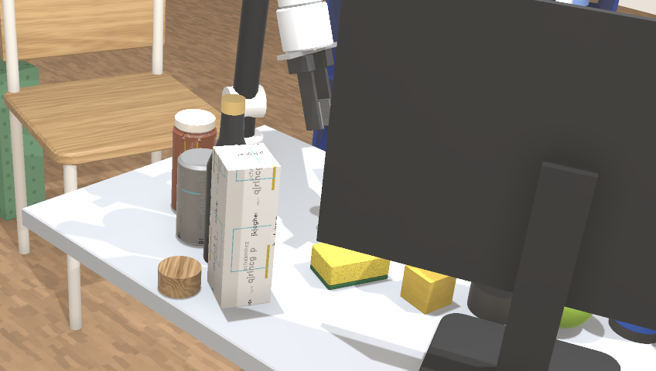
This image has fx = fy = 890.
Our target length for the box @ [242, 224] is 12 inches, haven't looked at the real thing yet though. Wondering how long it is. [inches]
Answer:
8 inches
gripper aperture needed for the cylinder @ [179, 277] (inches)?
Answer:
2.1 inches
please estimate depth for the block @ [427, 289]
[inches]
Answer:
43.9 inches
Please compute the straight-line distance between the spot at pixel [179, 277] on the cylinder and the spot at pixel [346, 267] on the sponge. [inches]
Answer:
8.4 inches
